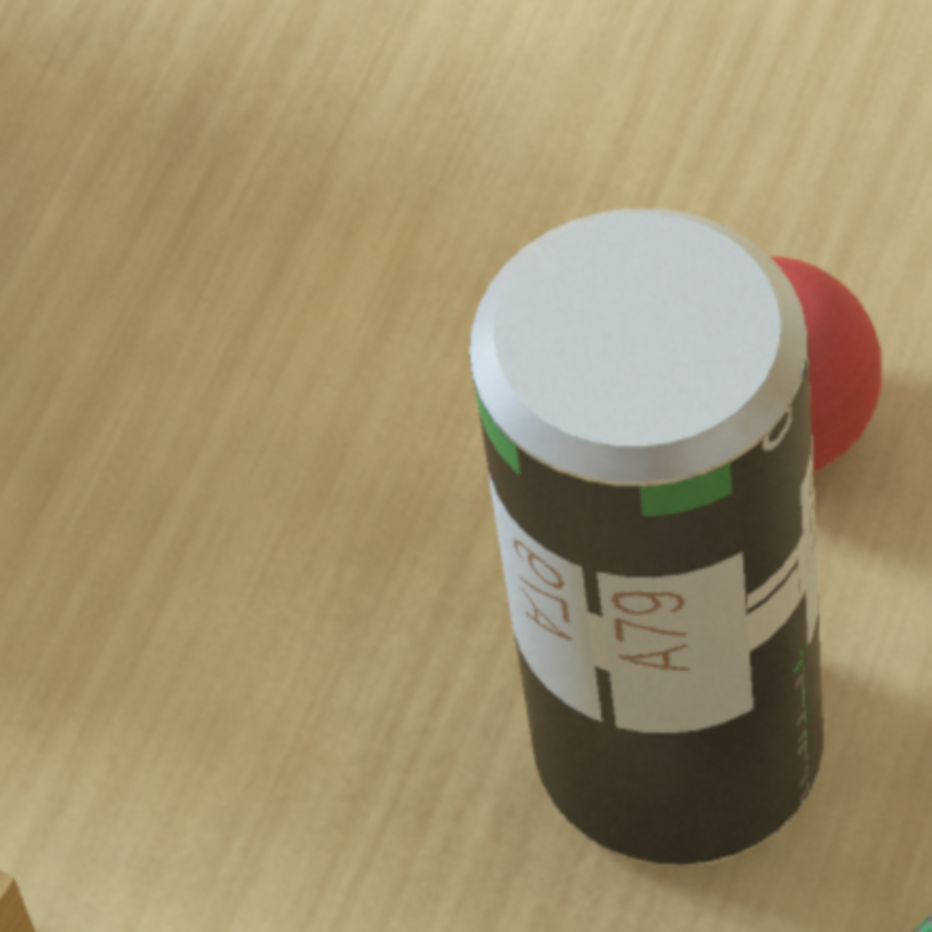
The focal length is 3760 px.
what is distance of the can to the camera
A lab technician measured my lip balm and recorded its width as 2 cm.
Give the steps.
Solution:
Actual span ≈ 5.1 cm
Opposite edges: (500, 543), (814, 530)
Span in the image = √((814 - 500)² + (543 - 530)²) = 314 px
Distance = focal length · actual span / span in the image = 3760 · 5.1 / 314 = 61.1 cm
